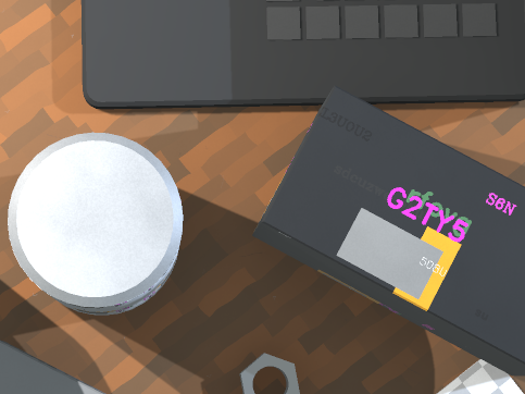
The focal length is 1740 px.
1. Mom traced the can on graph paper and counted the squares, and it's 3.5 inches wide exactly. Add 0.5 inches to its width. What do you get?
It works out to 4 inches.
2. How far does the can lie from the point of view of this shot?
It's 34.1 inches away.
